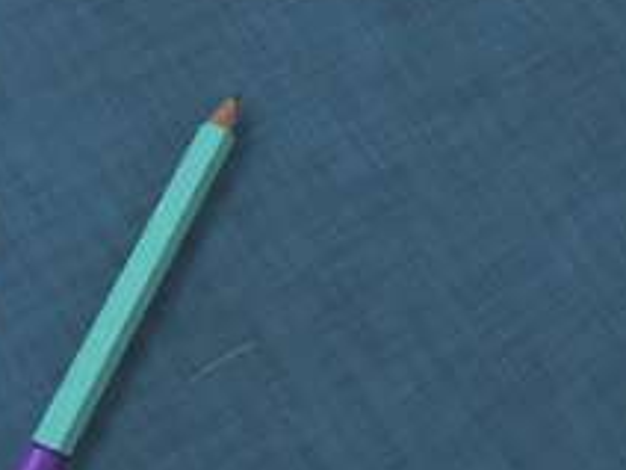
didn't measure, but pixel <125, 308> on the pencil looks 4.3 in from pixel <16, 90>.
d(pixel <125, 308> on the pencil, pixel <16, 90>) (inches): 2.2
